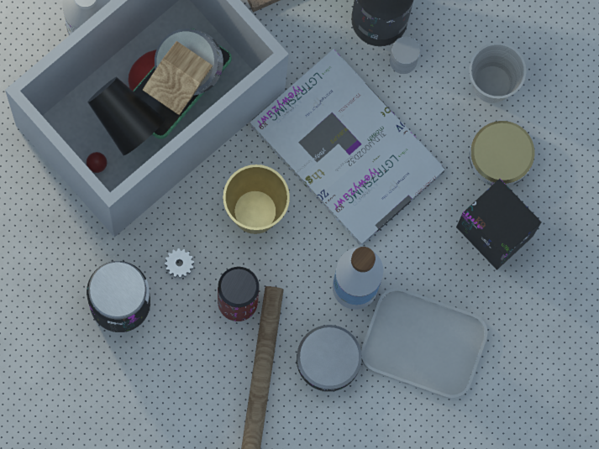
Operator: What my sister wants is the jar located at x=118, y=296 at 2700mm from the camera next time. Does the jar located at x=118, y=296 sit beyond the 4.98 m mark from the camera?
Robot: no
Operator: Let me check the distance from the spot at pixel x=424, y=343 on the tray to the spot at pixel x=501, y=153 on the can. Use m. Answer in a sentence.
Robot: In the real scene, the spot at pixel x=424, y=343 on the tray and the spot at pixel x=501, y=153 on the can are separated by 0.27 m, point to point.
